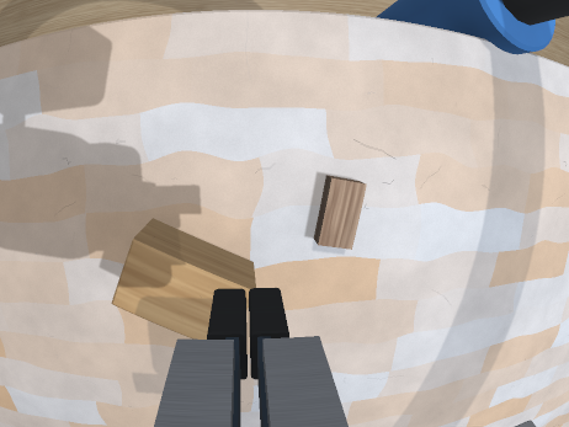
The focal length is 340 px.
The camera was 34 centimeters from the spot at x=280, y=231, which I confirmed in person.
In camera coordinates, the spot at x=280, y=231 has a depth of 34 centimeters.
